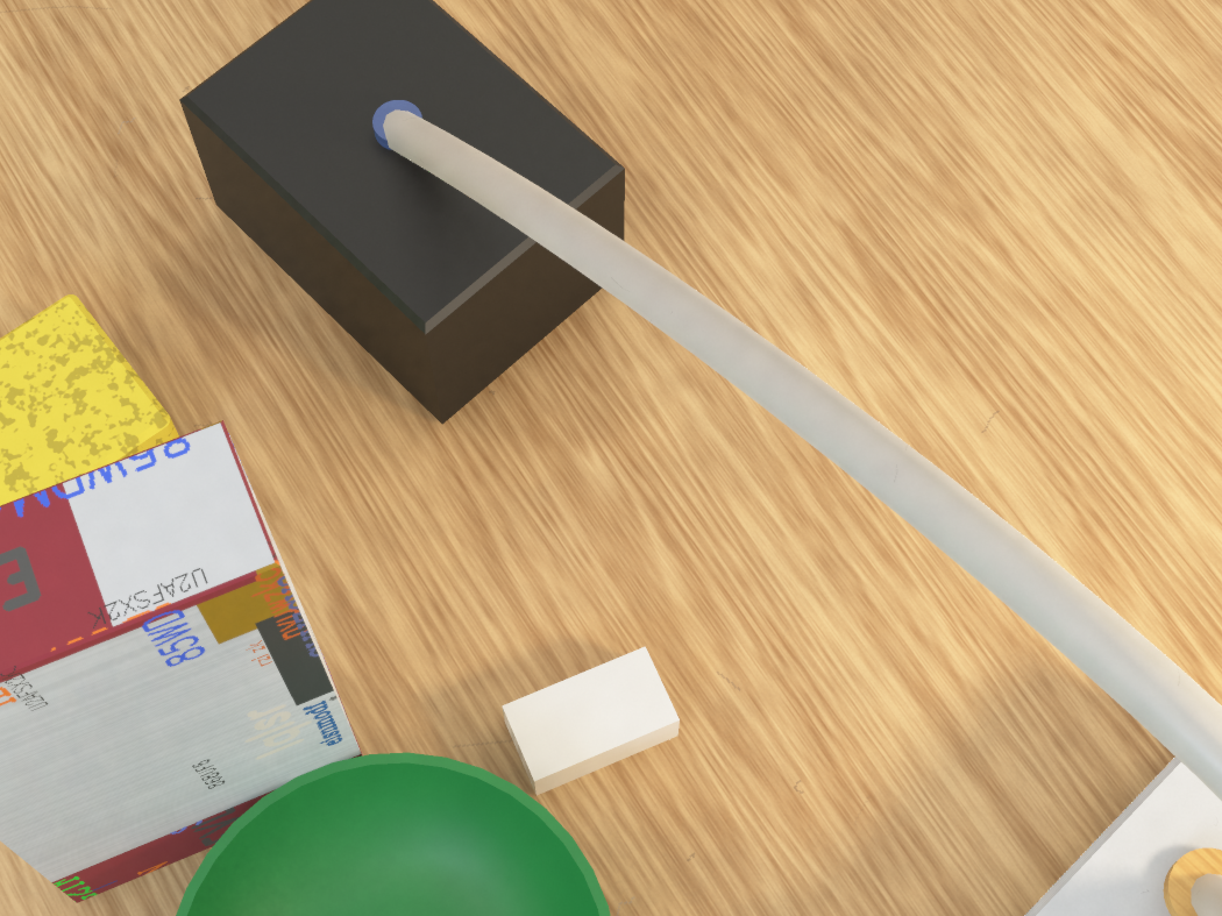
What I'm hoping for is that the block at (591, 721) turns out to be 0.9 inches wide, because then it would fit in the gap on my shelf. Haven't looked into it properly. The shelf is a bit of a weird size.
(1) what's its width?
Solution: 1.1 inches
